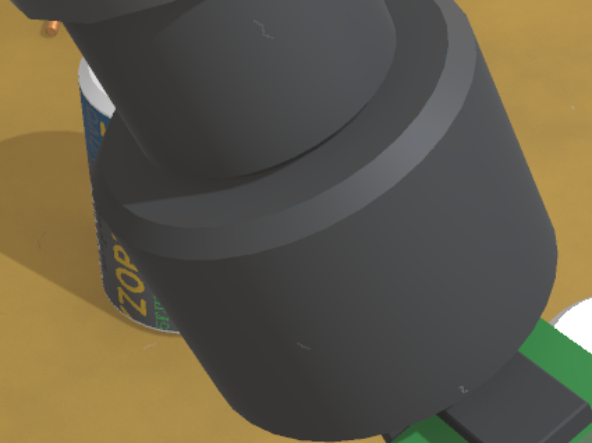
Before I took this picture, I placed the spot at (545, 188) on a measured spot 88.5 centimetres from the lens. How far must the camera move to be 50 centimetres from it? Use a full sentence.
That comes to 38.5 centimetres.

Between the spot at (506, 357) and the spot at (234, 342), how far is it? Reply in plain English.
Straight-line distance, the spot at (234, 342) to the spot at (506, 357): 7.1 centimetres.

